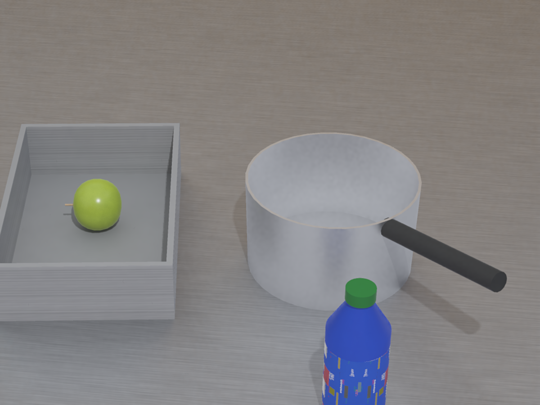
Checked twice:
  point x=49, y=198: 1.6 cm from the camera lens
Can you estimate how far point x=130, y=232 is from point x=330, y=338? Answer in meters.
0.41 m

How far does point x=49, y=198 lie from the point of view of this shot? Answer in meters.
About 1.6 m, going by the photo. Is 1.6 cm a typo?

